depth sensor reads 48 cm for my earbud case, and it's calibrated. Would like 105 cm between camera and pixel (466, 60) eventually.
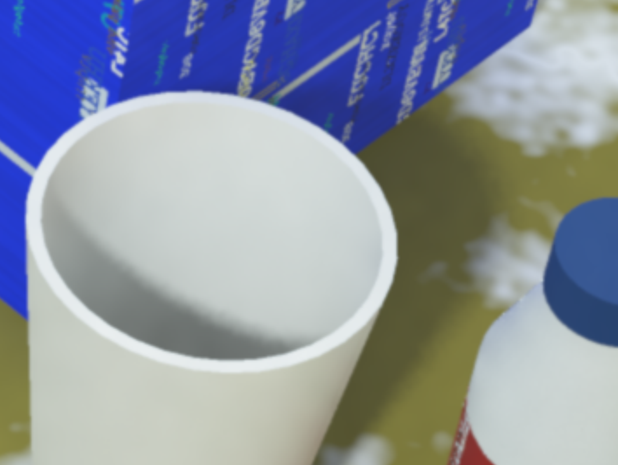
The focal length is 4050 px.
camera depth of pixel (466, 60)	104 cm
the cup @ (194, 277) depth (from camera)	92 cm
